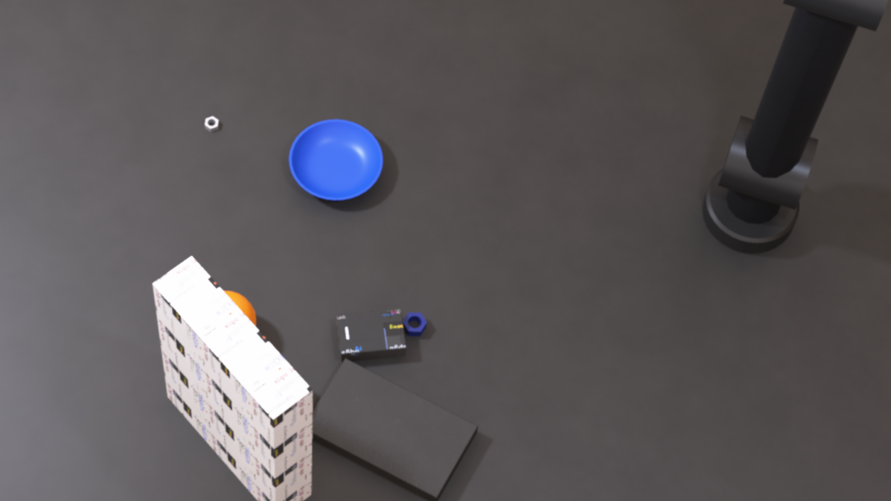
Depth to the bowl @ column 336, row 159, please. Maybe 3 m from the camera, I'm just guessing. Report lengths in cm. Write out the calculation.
Real span ≈ 11.6 cm
Edge pixels: (289, 160), (382, 160)
Span in pixels = 382 - 289 = 93 px
Focal length ≈ 2110 px
Distance from the camera = focal length × real span / span in pixels = 2110 × 11.6 / 93 = 263.2 cm
